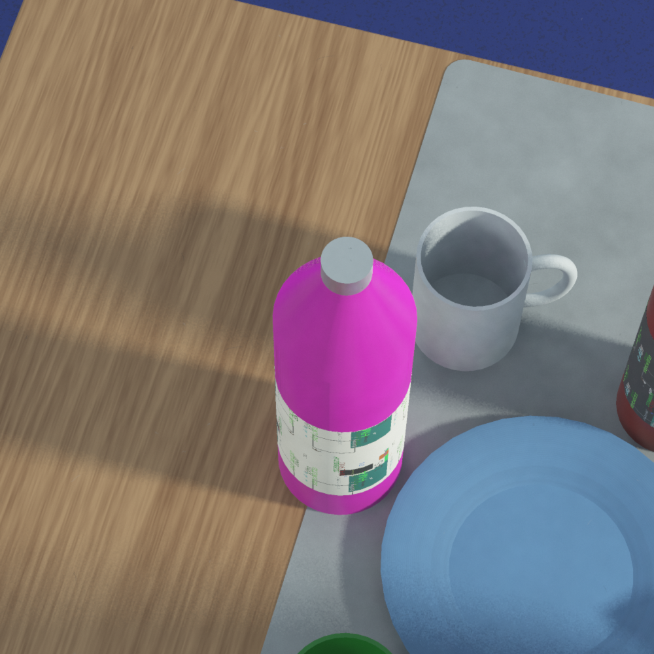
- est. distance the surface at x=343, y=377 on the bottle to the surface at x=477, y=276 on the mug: 31 cm
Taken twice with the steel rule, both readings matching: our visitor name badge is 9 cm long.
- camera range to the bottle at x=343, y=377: 125 cm
